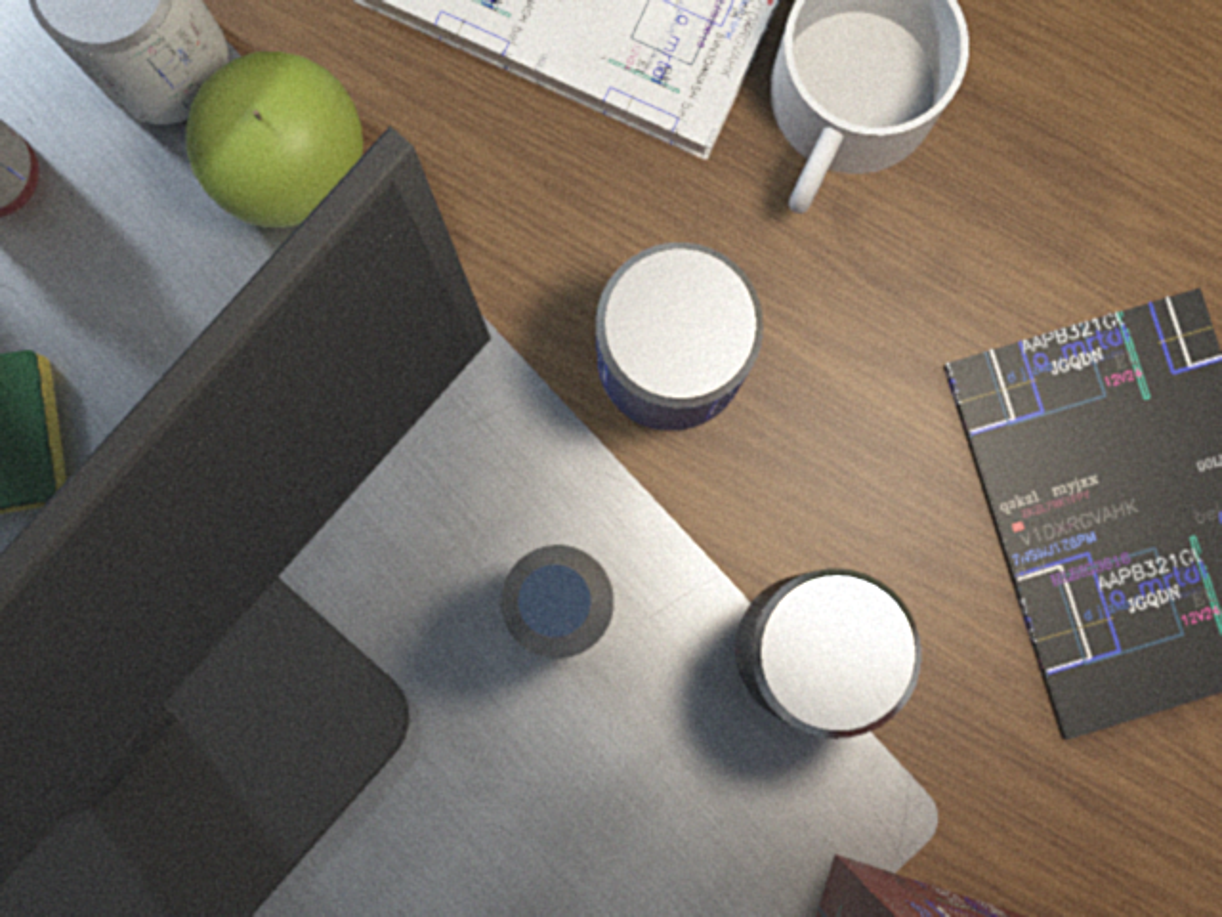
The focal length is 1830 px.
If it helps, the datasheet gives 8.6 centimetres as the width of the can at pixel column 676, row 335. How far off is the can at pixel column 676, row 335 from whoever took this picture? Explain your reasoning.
Real size = 8.6 cm (your figure)
Edge pixels: (598, 337), (760, 337)
Size in the image = 760 - 598 = 162 px
Depth = focal length * real size / size in the image = 1830 * 8.6 / 162 = 97.1 cm
